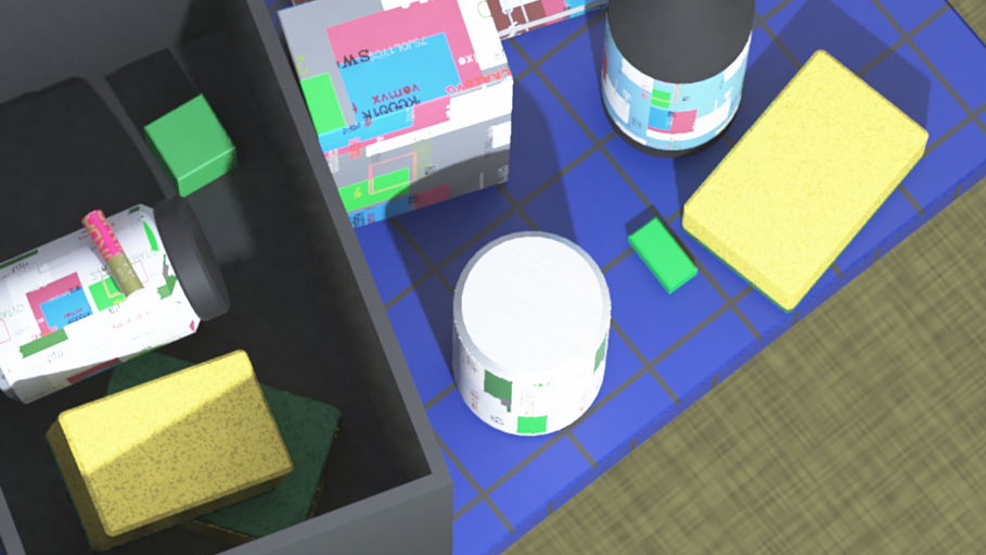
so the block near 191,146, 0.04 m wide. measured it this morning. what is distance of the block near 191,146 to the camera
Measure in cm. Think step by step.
Actual size = 4.0 cm (as stated)
Edge pixels: (160, 164), (222, 127)
Size in the image = sqrt((222 - 160)^2 + (164 - 127)^2) = 72 px
Focal length ≈ 5970 px
Depth = focal length * actual size / size in the image = 5970 * 4.0 / 72 = 331.7 cm
